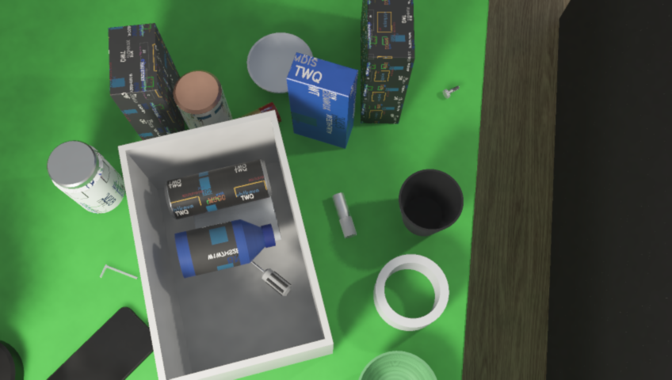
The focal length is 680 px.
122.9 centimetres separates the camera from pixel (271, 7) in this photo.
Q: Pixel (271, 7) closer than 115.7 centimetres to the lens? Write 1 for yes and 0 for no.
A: 0
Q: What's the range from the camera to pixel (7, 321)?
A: Approx. 106 centimetres
